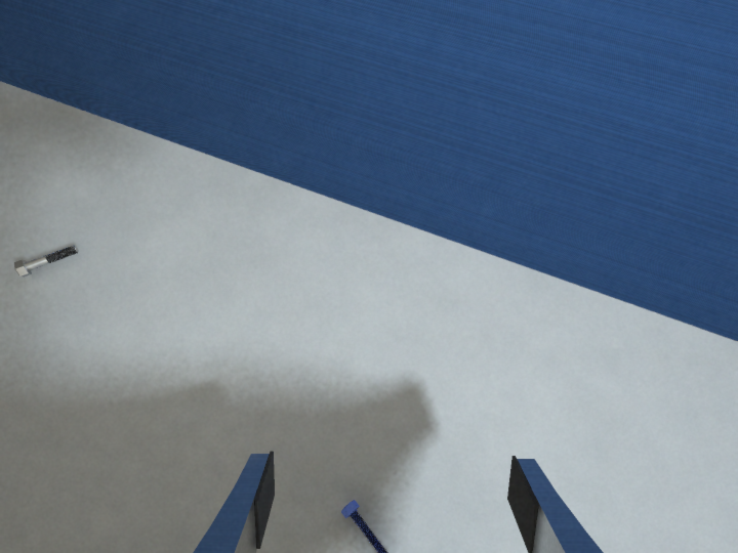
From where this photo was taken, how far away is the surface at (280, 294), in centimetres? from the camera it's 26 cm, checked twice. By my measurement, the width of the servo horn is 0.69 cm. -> 26 cm
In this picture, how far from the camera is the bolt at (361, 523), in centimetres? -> 20 cm
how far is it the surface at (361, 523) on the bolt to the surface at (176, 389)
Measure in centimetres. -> 10.4 cm
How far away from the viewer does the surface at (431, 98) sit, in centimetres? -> 65.2 cm
